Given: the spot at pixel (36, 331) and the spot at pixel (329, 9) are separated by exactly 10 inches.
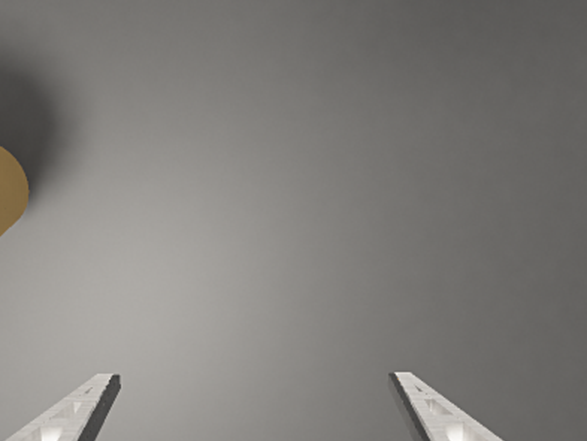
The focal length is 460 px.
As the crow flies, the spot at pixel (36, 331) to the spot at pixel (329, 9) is 10 inches.
